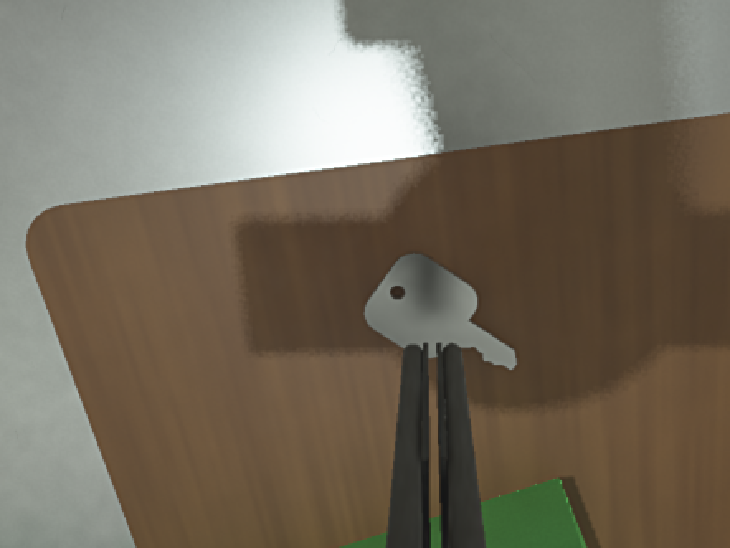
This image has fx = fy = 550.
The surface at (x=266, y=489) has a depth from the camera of 17 cm.
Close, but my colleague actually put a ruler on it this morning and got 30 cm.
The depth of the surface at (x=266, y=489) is 30 cm.
